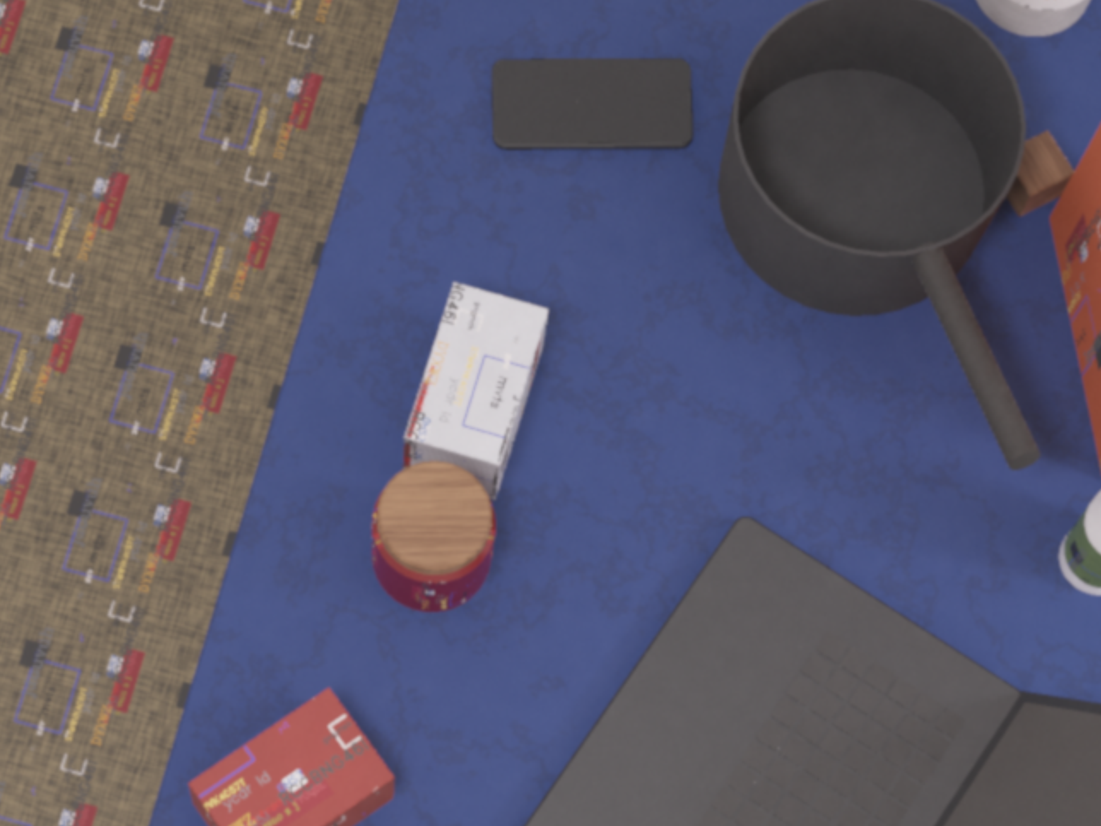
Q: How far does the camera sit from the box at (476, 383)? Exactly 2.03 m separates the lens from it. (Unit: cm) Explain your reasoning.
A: Distance from the camera = 203.0 cm (from the question)
Answer: 203.0 cm
